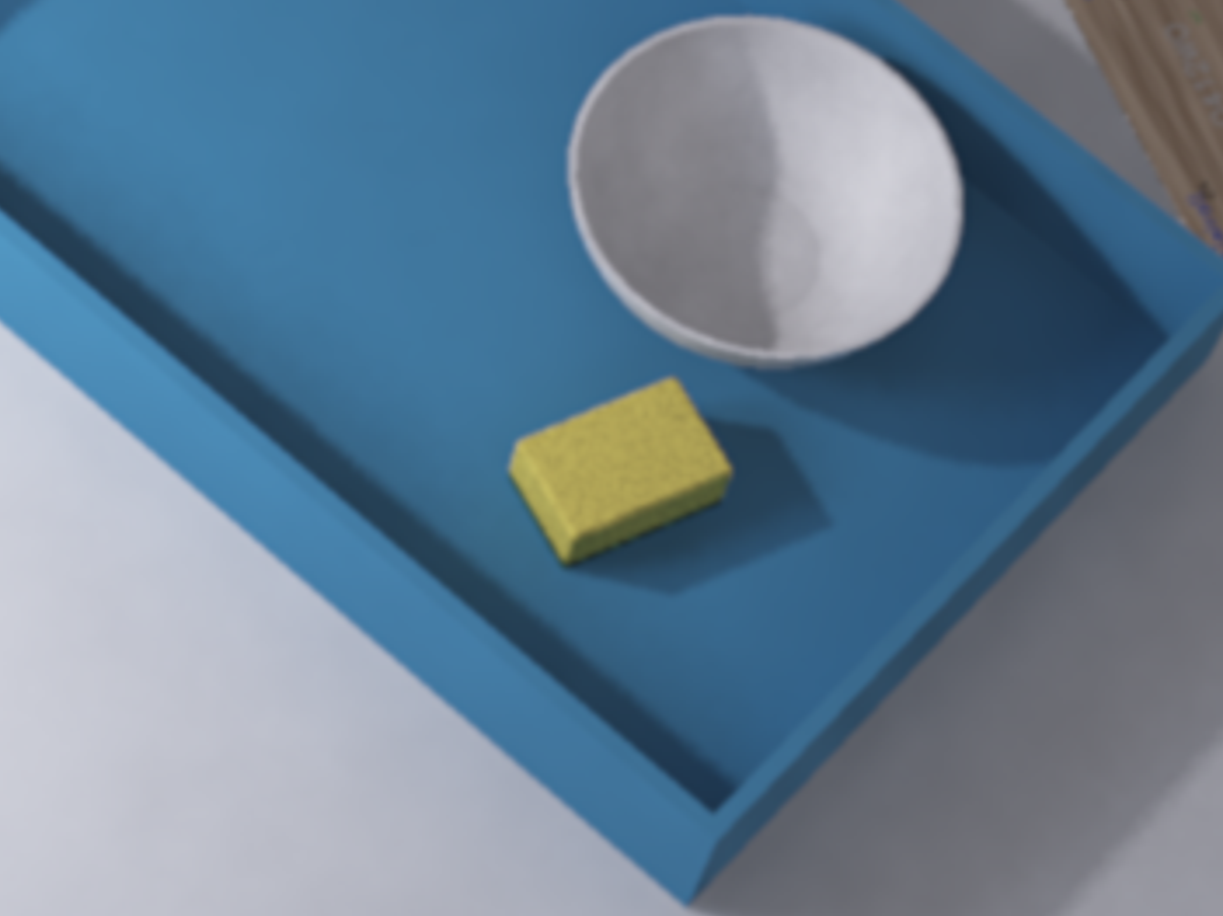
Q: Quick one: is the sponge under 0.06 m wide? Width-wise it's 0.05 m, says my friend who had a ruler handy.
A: yes
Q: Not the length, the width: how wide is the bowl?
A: 0.15 m
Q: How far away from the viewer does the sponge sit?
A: 1.78 m
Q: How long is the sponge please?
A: 0.07 m
